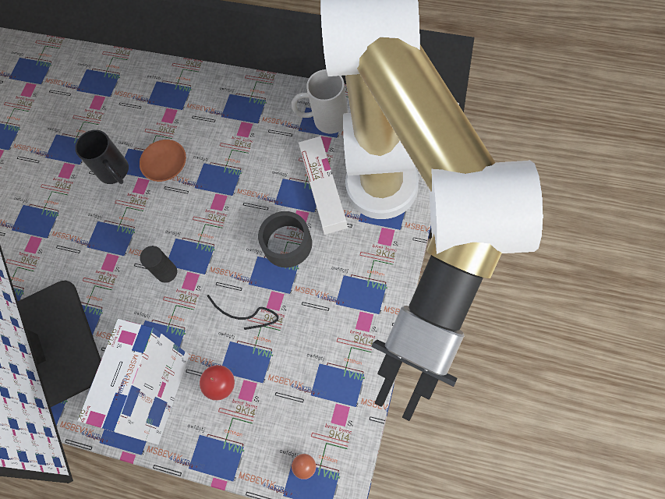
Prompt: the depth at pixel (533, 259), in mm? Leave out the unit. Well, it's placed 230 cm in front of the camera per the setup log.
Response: 2300

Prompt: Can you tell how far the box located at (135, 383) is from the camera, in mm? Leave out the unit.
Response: 1183

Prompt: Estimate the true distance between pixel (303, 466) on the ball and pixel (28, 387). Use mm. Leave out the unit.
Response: 537

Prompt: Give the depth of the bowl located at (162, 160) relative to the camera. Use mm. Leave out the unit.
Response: 1592

